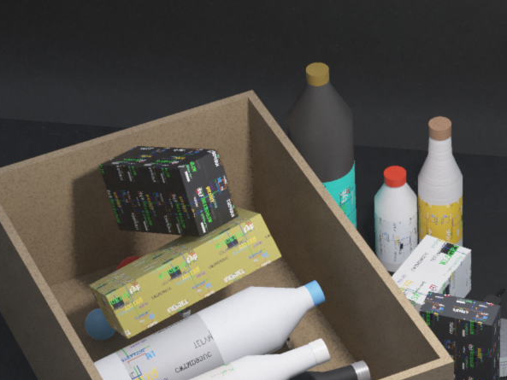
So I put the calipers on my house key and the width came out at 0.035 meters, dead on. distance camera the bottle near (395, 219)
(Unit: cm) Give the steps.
Real size ≈ 5.7 cm
Edge pixels: (374, 218), (416, 218)
Size in pixels = 416 - 374 = 42 px
Focal length ≈ 2590 px
Depth = focal length · real size / size in pixels = 2590 · 5.7 / 42 = 351.5 cm
